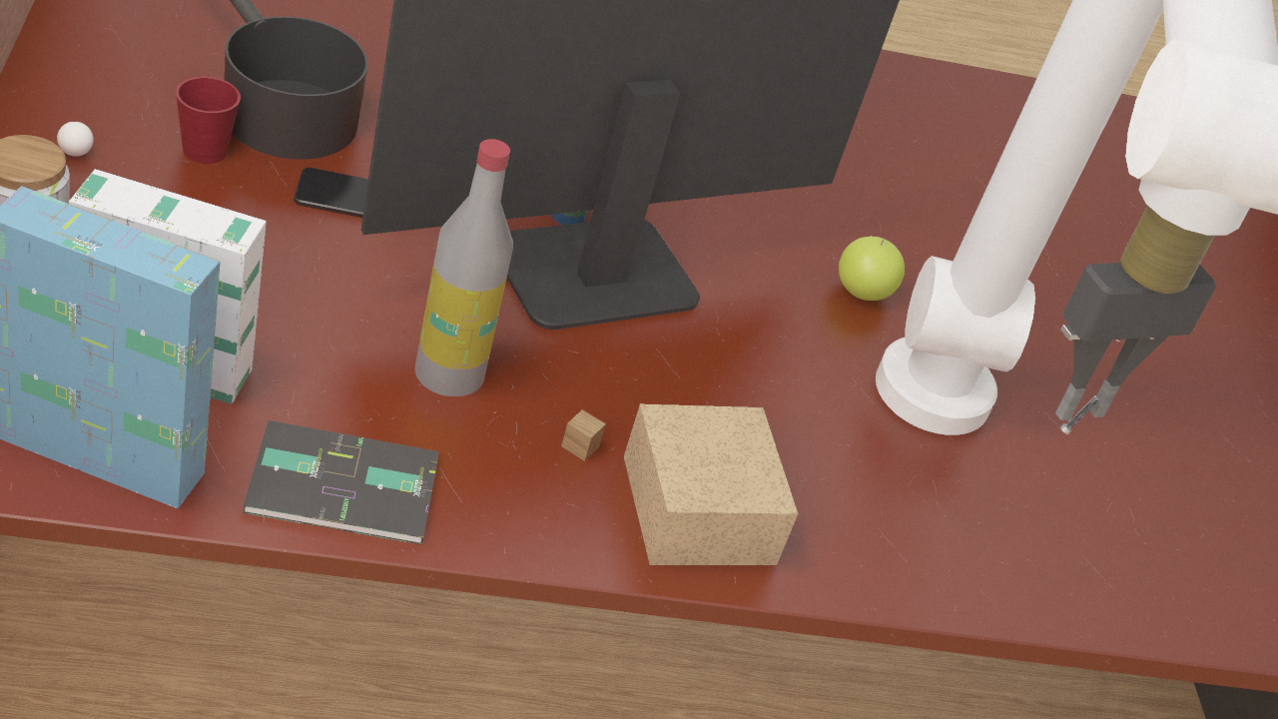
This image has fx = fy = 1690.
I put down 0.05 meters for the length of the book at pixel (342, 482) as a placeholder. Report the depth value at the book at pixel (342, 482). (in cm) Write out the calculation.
Actual size ≈ 17.4 cm
Edge pixels: (254, 466), (429, 498)
Size in pixels = √((429 − 254)² + (498 − 466)²) = 178 px
Distance from the camera = focal length × actual size / size in pixels = 1690 × 17.4 / 178 = 165.2 cm
